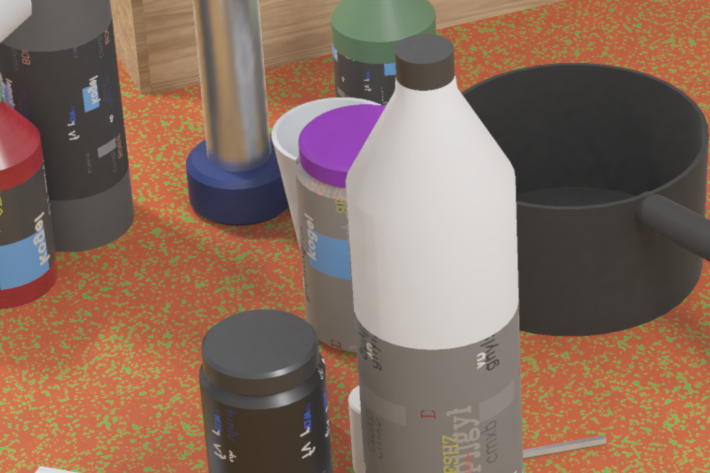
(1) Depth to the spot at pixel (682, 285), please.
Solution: 1.85 m
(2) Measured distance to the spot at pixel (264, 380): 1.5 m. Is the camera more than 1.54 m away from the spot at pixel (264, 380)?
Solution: No
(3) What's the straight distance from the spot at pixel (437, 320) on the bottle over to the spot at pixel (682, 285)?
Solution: 0.32 m
